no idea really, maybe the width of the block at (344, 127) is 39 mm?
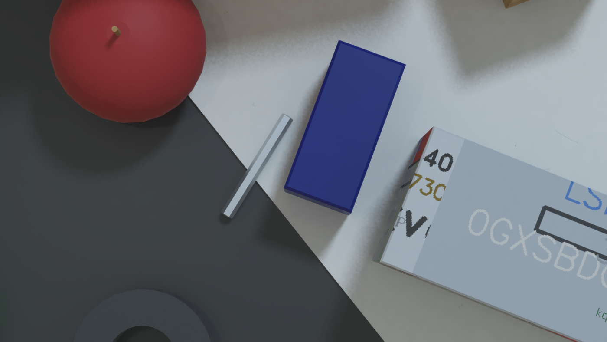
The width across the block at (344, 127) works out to 32 mm.
